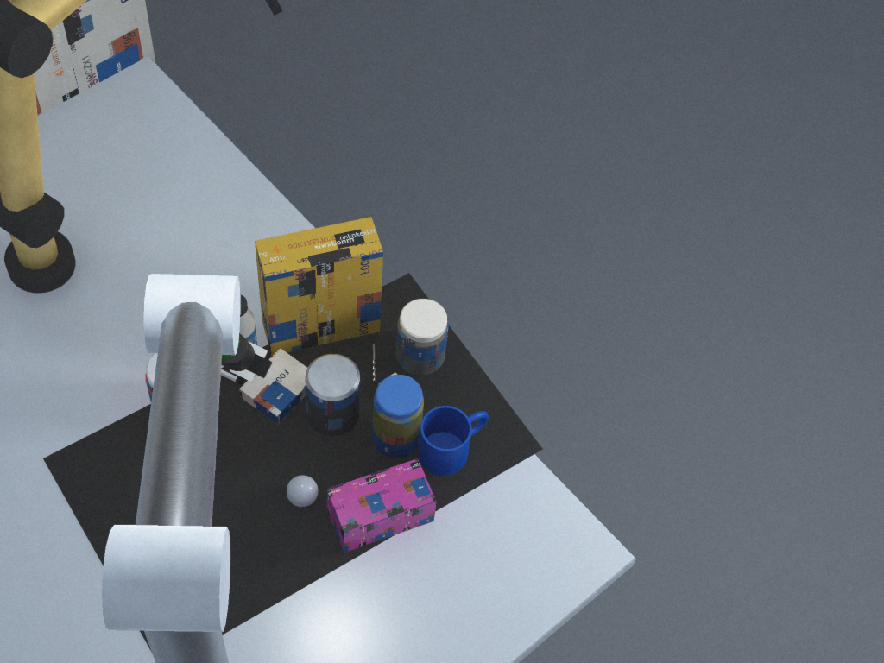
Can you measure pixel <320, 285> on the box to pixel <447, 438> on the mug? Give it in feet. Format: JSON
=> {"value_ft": 0.9}
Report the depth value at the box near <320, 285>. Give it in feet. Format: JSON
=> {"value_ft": 6.1}
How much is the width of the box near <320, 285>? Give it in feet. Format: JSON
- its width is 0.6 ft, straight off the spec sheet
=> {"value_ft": 0.6}
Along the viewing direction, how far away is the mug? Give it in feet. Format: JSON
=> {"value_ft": 6.8}
